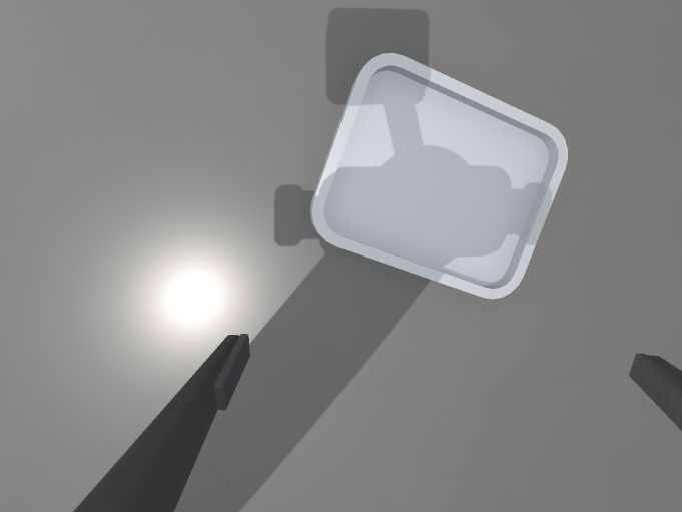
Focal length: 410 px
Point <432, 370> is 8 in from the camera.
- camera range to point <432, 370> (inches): 8
